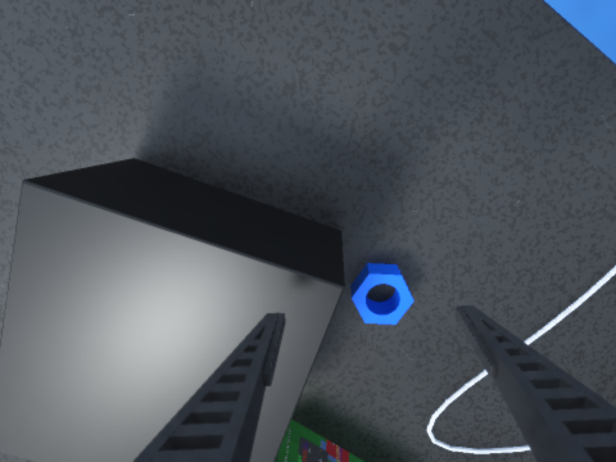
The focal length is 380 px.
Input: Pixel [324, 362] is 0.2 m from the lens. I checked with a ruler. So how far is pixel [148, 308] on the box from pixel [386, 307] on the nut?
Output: Approx. 0.106 m
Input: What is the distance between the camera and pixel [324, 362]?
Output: 0.2 m
